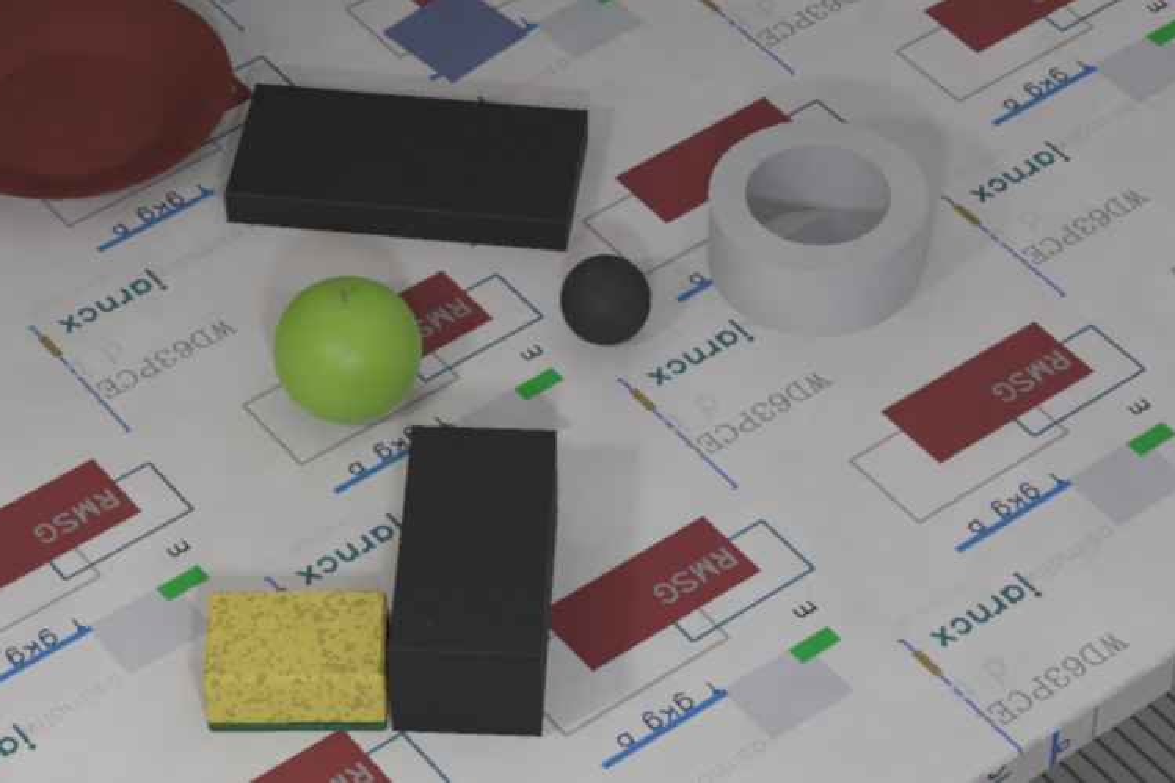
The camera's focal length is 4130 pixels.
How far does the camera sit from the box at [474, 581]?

1.95 m

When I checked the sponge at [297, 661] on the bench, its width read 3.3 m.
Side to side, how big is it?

Roughly 0.09 m. The 3.3 m figure must have the wrong number or unit.

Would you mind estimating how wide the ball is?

0.05 m

